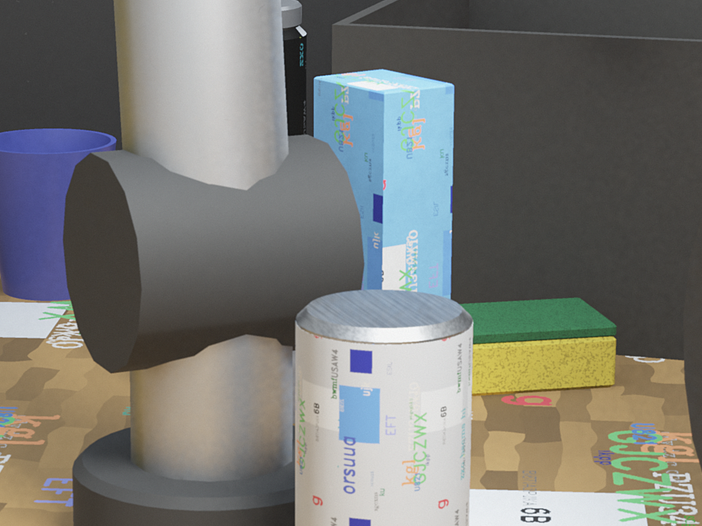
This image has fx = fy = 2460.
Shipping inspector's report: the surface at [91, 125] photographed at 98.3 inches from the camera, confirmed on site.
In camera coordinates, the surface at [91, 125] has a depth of 98.3 inches.
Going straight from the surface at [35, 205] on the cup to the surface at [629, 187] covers 18 inches.
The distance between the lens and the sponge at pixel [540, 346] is 65 inches.
